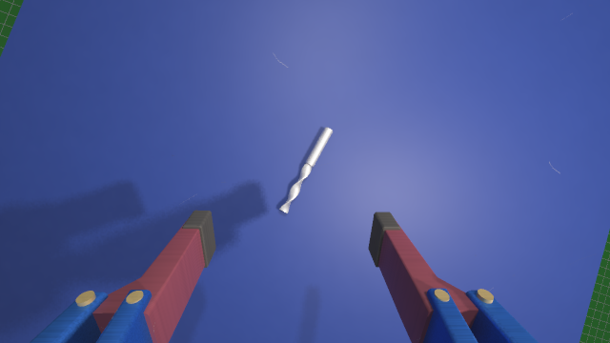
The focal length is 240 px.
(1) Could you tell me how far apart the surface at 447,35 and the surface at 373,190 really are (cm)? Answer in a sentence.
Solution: The direct distance between the surface at 447,35 and the surface at 373,190 works out to 18.5 cm.
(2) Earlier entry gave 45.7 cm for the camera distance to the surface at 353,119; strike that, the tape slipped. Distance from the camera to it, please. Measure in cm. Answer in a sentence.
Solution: The camera sees the surface at 353,119 at a depth of 24.9 cm.
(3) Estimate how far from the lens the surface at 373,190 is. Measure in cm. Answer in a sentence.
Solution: Seen from the camera, the surface at 373,190 lies at a depth of 25 cm.
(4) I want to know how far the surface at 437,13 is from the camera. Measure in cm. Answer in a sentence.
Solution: Measured from the camera, the surface at 437,13 is 26.1 cm away.
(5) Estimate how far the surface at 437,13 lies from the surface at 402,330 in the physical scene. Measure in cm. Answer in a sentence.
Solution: In the real scene, the surface at 402,330 and the surface at 437,13 are separated by 33.5 cm, point to point.
